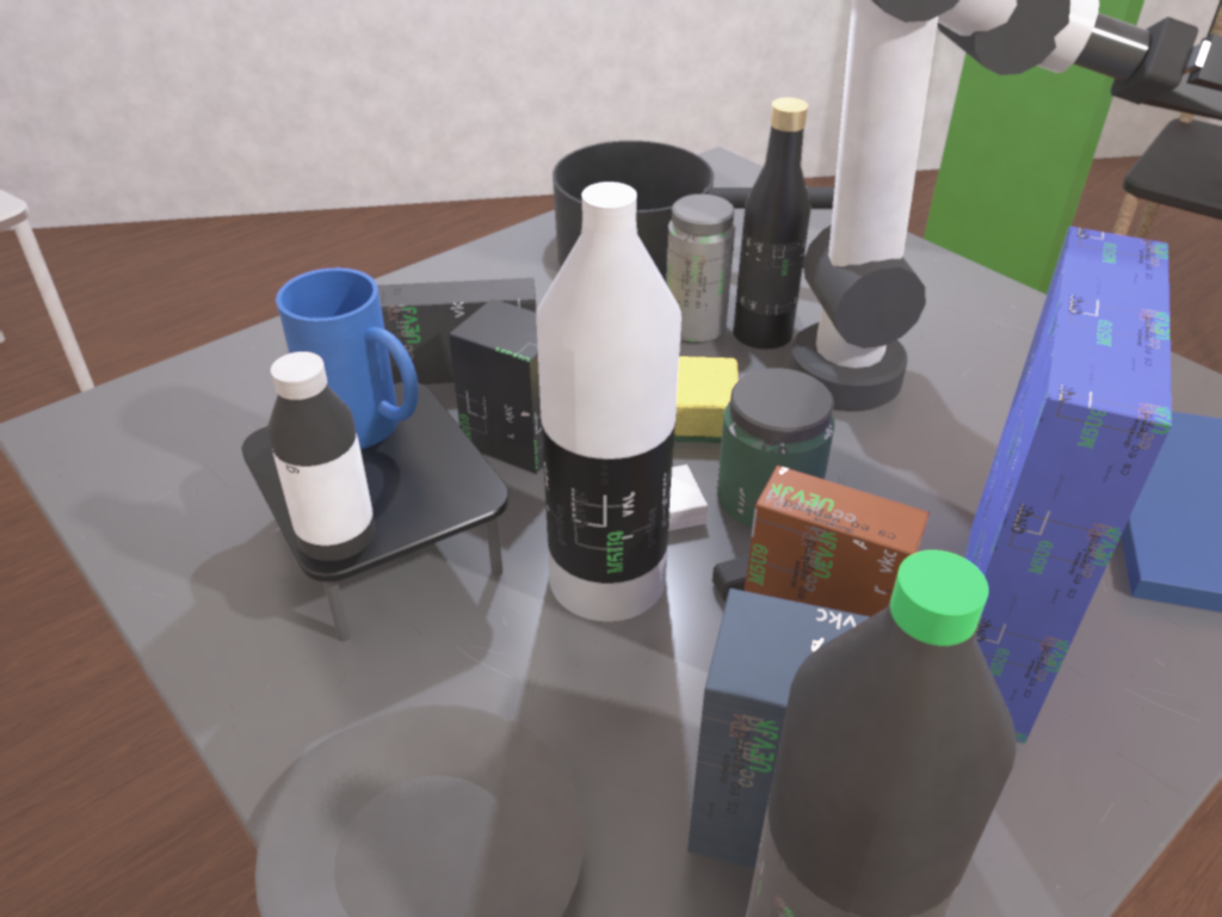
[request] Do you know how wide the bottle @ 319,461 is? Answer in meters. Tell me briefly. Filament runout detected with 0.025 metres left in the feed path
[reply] Looks like 0.05 metres.
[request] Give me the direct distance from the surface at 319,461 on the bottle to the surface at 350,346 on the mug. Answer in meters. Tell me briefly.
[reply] Approximately 0.116 metres.
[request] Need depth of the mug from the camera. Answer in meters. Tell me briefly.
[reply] About 0.711 metres from the camera.
